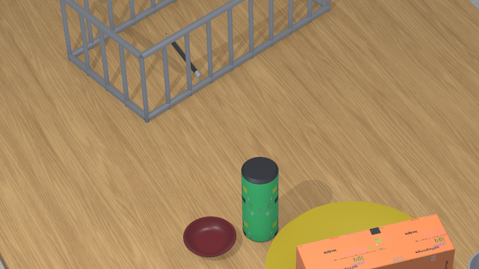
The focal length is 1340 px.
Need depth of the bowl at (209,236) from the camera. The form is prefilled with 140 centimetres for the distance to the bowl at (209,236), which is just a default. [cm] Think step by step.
Actual span ≈ 7.8 cm
Opposite edges: (183, 236), (236, 236)
Span in pixels = 236 - 183 = 53 px
Distance from the camera = focal length · actual span / span in pixels = 1340 · 7.8 / 53 = 197.2 cm
